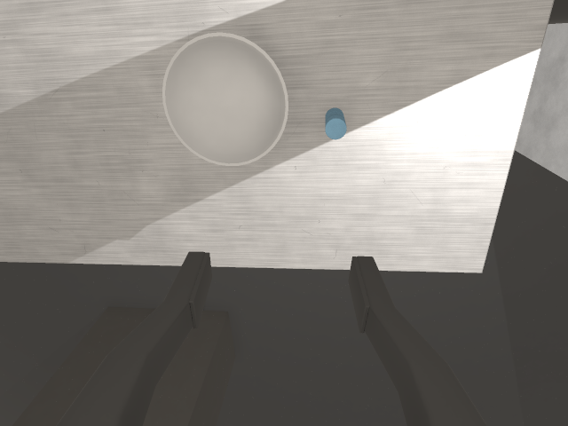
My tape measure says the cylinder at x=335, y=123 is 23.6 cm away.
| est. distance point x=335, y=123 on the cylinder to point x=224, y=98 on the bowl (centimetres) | 9.6 |
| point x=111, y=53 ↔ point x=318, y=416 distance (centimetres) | 160 |
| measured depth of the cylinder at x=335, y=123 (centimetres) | 23.6 |
